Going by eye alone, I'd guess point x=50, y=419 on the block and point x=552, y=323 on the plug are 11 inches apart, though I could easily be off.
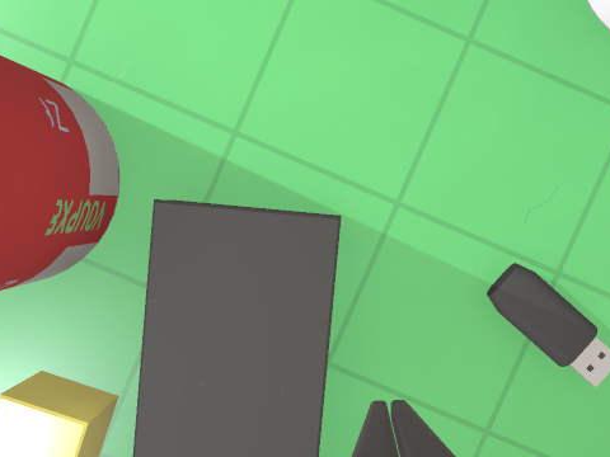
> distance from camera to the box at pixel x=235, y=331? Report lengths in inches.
6.9 inches
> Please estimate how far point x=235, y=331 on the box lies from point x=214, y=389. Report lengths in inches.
0.7 inches
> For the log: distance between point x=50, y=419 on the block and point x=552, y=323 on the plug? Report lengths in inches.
5.9 inches
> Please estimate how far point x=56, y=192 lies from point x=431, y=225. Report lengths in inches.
4.3 inches
